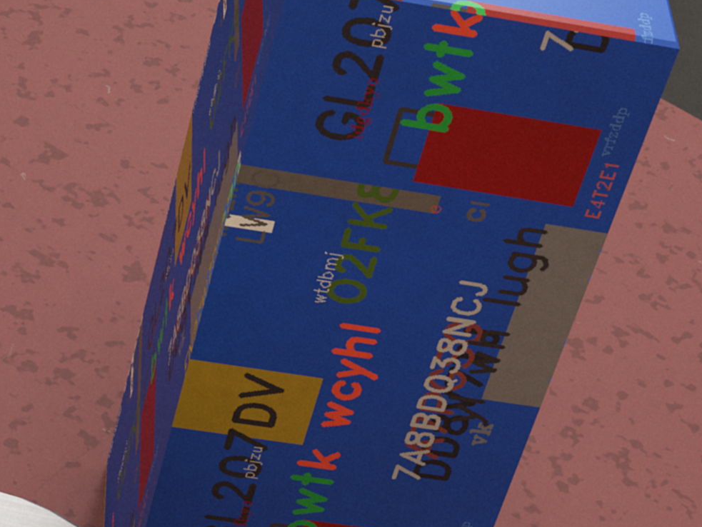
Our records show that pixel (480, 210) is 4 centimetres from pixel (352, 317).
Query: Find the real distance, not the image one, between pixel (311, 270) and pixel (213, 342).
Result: 3 centimetres.
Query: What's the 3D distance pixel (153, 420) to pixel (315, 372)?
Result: 6.3 centimetres.
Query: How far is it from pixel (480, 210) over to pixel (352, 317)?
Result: 4 centimetres.
